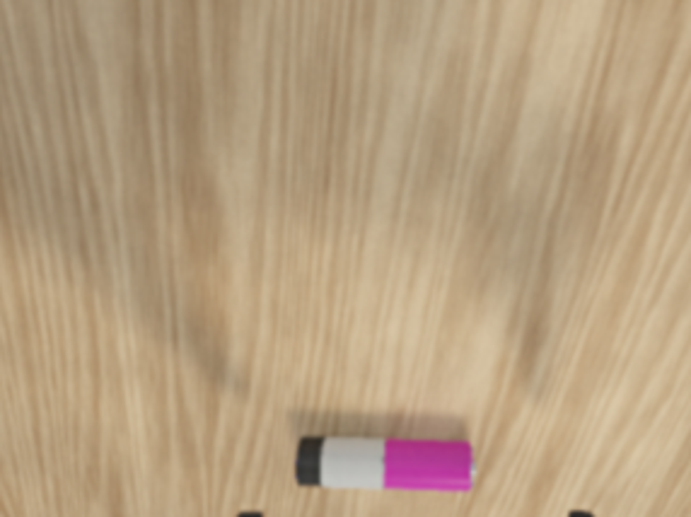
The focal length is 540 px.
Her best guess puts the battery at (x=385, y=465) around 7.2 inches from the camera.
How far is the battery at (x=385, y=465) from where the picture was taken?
5.7 inches, roughly.
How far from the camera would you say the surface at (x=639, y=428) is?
It's about 5.6 inches away.
